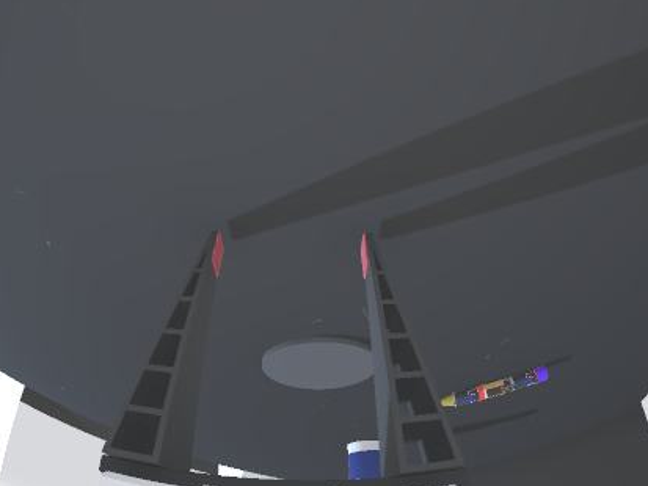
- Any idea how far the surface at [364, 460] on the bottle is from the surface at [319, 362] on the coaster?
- 0.293 m.
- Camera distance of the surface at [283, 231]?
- 0.173 m.
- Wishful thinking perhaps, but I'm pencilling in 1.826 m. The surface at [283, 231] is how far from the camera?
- 0.173 m.
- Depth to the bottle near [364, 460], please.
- 0.46 m.
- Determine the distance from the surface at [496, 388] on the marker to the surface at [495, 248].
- 0.214 m.
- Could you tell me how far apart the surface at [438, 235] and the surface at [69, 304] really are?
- 0.247 m.
